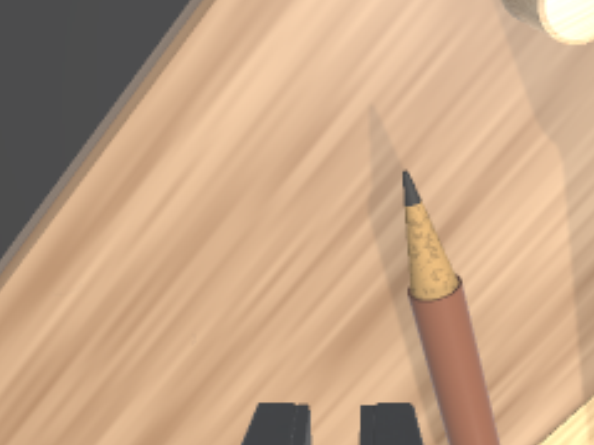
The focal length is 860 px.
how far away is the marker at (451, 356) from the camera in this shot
0.218 m
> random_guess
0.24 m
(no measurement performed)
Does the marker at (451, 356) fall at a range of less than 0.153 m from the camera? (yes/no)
no
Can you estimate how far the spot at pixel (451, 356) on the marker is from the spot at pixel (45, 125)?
0.712 m
